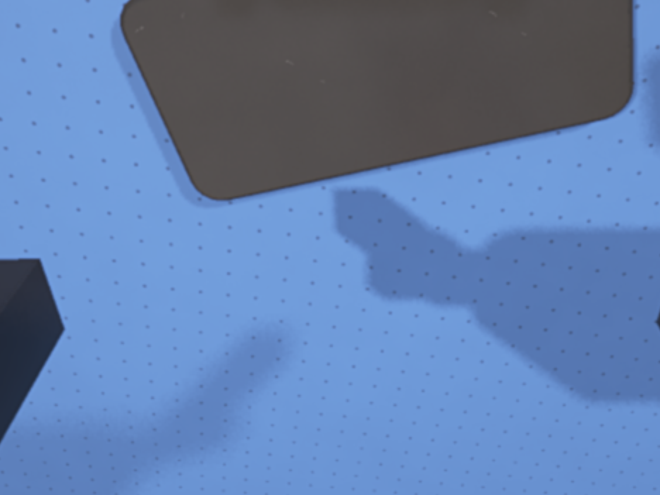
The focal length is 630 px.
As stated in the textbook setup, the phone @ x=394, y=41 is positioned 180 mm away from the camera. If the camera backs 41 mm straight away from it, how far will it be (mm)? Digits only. 221
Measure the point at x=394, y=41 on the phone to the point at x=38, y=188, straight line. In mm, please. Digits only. 133
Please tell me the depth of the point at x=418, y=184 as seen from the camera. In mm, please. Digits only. 216
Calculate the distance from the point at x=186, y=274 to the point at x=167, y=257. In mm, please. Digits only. 10
